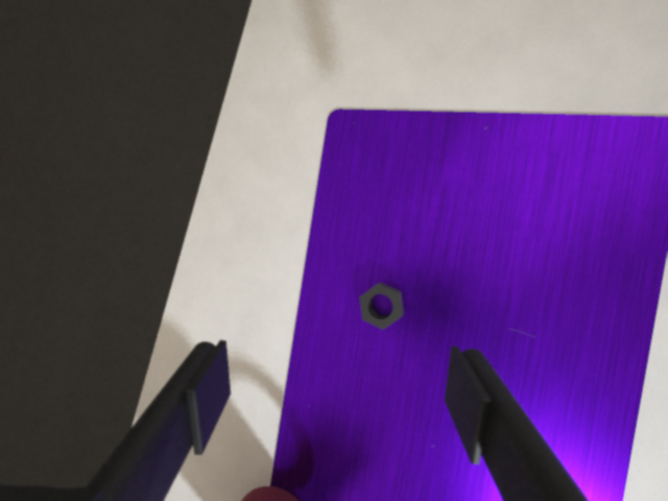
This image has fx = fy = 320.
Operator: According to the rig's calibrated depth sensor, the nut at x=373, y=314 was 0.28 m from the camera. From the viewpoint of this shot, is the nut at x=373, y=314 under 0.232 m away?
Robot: No
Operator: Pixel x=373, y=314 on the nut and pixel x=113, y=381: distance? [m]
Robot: 2.245 m
